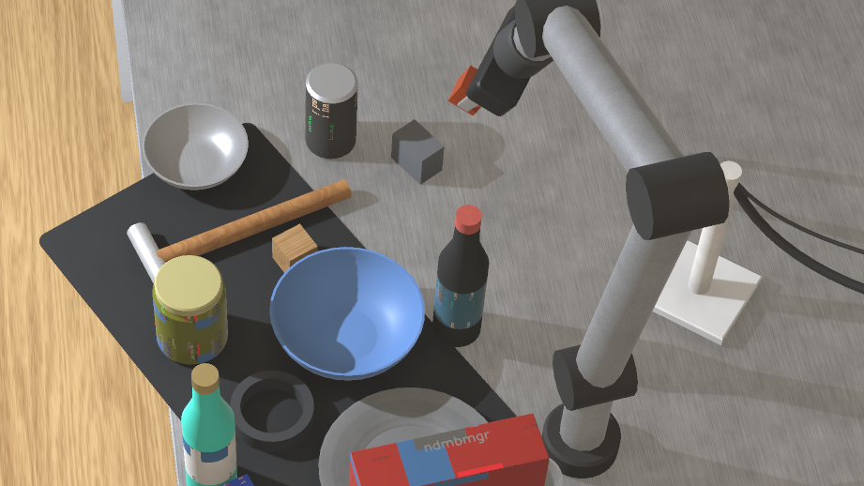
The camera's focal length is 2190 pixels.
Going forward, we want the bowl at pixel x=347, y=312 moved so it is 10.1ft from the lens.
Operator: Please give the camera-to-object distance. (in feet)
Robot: 8.9ft
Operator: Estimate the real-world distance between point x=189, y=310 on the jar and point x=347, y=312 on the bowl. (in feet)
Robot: 0.8ft
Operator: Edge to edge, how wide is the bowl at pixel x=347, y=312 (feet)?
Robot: 0.6ft
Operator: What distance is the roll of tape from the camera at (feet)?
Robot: 8.7ft
